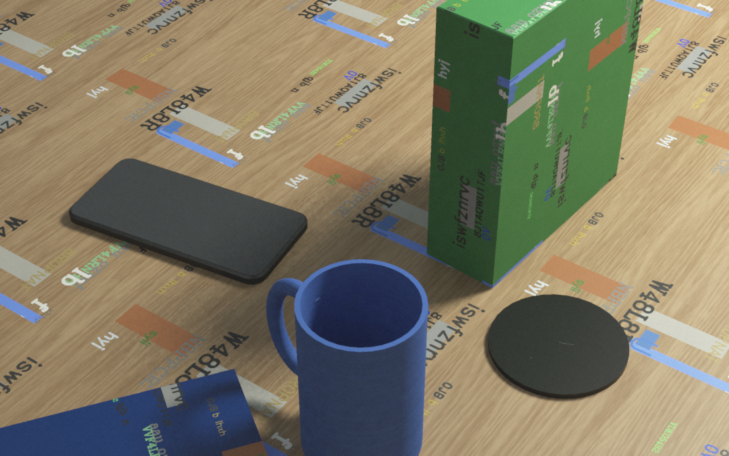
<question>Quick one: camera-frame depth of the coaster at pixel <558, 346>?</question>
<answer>32.5in</answer>
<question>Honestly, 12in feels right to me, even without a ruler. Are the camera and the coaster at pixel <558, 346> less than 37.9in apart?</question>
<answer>yep</answer>
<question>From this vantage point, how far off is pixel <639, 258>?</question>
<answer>35.2in</answer>
